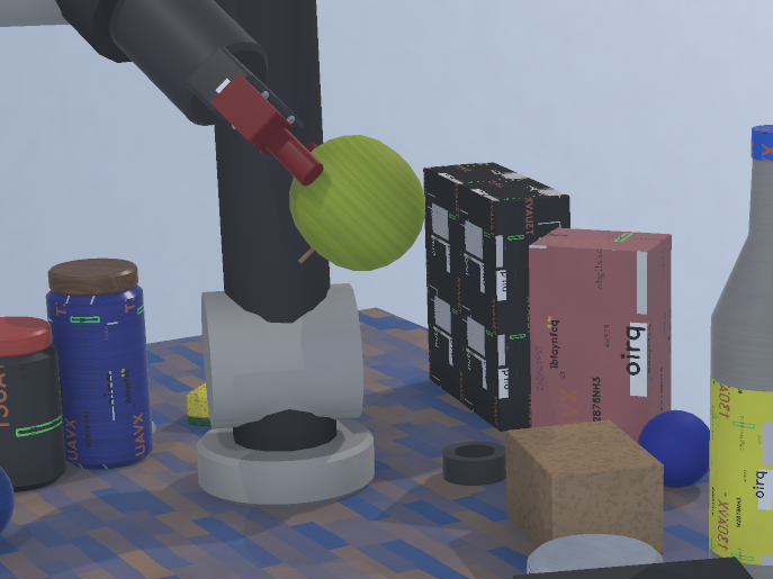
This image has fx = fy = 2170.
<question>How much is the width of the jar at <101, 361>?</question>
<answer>0.07 meters</answer>
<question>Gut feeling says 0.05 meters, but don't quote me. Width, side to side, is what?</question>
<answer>0.07 meters</answer>
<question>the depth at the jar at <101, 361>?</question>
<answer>1.62 meters</answer>
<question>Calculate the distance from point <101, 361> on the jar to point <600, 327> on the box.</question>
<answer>0.37 meters</answer>
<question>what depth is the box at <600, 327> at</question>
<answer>1.61 meters</answer>
